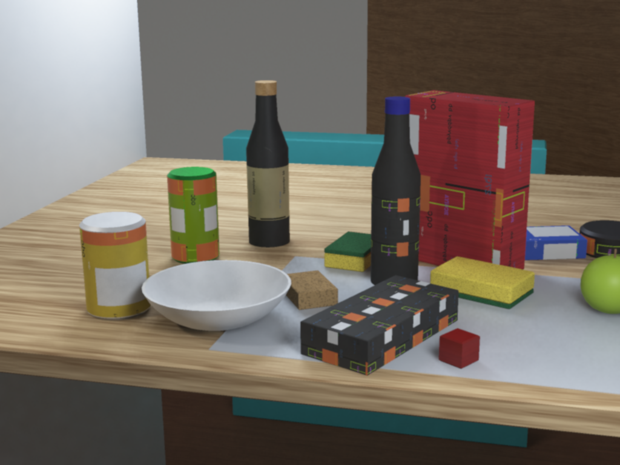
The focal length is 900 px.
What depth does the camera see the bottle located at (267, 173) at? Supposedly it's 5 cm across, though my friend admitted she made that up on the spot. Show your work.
Actual size ≈ 5.8 cm
Endpoints: (246, 164), (288, 163)
Size in pixels = √((288 − 246)² + (164 − 163)²) = 42 px
Depth = focal length × actual size / size in pixels = 900 × 5.8 / 42 = 124.3 cm
